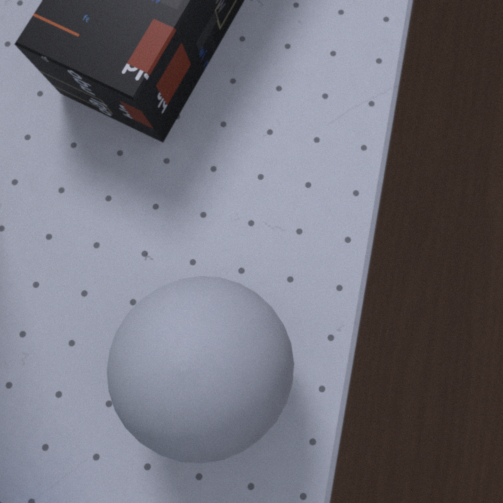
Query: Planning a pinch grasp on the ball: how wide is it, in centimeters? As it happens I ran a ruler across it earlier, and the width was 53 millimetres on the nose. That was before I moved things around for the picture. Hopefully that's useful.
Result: 5.3 cm.
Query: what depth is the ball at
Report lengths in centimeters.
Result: 16.7 cm.
